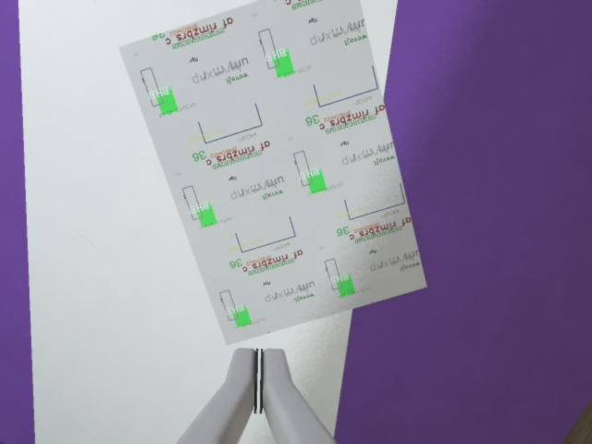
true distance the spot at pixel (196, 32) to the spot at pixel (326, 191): 18 centimeters
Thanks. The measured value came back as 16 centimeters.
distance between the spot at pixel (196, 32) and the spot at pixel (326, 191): 16 centimeters
